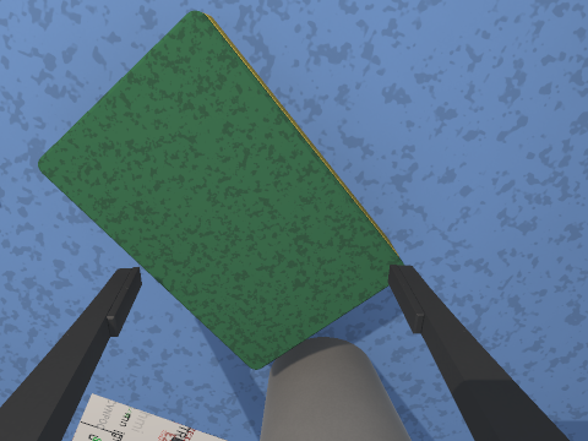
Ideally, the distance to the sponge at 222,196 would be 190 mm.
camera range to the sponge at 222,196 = 137 mm
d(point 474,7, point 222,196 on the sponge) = 101 mm
